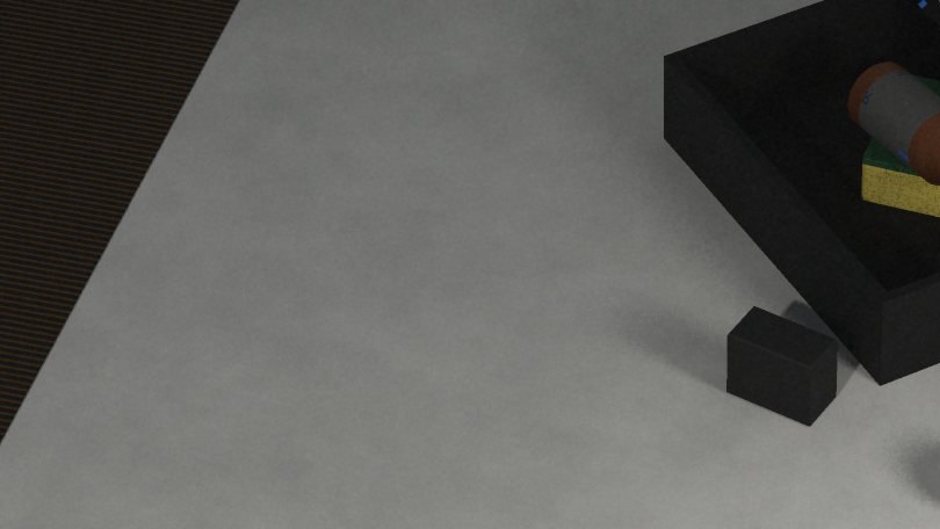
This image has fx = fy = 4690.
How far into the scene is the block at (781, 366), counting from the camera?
3.11 m
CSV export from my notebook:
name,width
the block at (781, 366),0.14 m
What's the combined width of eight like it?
1.12 m
